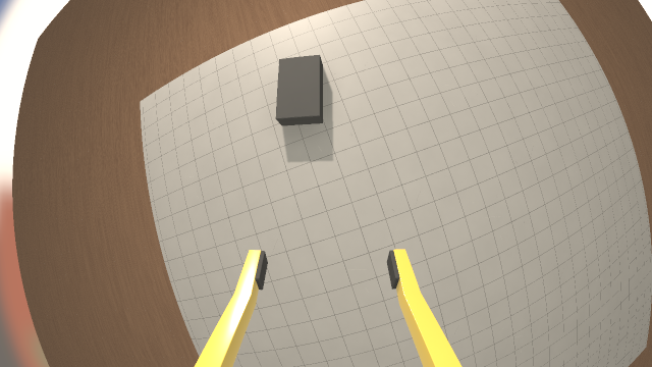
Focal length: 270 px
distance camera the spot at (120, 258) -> Roughly 145.3 centimetres.
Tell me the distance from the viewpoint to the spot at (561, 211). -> Roughly 33.2 centimetres.
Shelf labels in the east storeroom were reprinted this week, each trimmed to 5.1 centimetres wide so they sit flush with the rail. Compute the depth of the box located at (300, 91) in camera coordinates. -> Roughly 37.7 centimetres.
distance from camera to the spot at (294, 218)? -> Roughly 39.3 centimetres.
